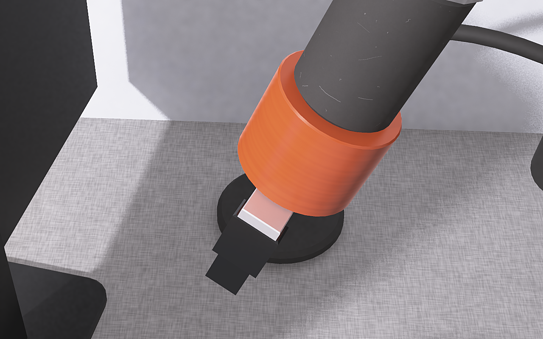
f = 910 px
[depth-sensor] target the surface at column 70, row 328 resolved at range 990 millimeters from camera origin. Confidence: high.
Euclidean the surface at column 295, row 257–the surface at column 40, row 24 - 388 millimeters.
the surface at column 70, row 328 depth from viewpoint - 990 millimeters.
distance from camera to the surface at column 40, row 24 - 944 millimeters.
